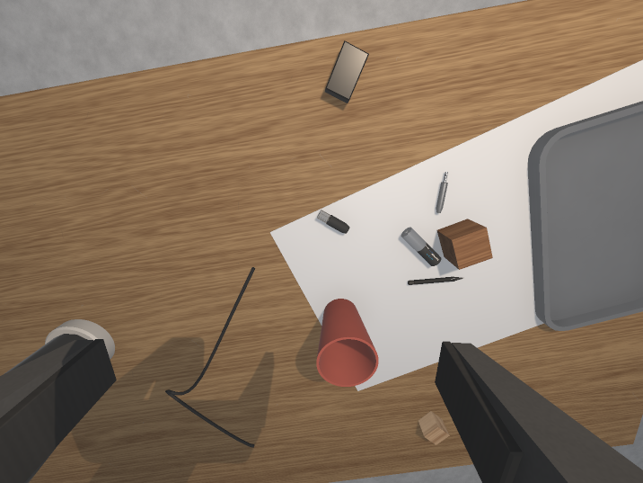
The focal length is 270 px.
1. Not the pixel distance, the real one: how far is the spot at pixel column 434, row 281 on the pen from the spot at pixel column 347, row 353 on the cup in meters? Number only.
0.166
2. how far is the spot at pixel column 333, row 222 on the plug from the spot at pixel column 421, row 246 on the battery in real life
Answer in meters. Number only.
0.126
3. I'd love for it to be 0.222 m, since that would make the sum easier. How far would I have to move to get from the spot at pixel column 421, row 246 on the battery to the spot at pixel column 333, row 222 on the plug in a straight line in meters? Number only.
0.126
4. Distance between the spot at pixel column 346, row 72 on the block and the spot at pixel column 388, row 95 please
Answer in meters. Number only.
0.061
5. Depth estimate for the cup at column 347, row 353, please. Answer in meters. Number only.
0.374
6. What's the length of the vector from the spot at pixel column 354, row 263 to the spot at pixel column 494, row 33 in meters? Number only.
0.318
